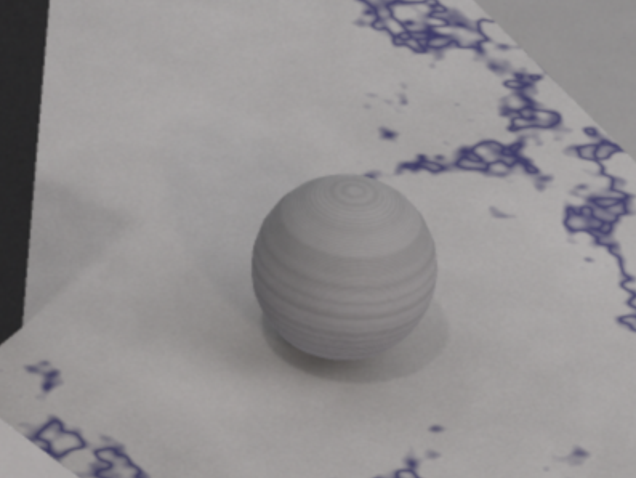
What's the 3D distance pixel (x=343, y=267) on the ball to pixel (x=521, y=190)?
98 millimeters.
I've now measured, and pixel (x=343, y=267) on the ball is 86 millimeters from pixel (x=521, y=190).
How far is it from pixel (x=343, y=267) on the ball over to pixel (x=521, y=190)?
86 millimeters.
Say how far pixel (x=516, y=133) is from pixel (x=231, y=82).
59 millimeters.
